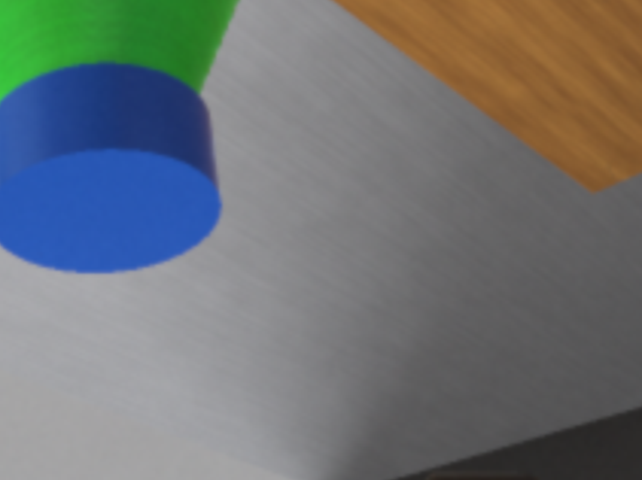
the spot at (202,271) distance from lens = 500 millimeters.
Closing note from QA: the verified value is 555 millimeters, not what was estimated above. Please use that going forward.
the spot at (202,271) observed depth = 555 millimeters.
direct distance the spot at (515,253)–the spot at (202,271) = 145 millimeters.
